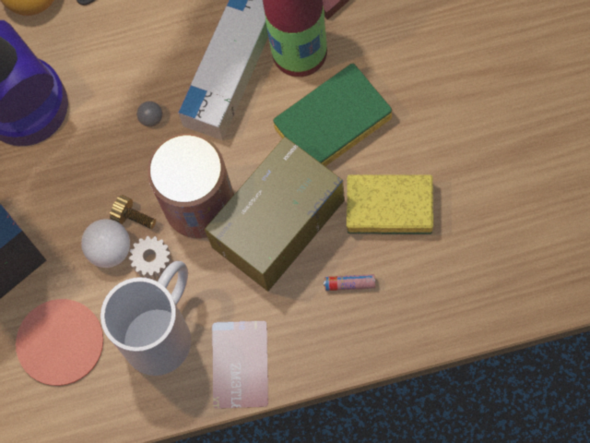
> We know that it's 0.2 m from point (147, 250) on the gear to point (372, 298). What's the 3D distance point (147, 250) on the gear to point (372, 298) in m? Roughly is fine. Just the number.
0.2
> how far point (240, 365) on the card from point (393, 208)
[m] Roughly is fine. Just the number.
0.2
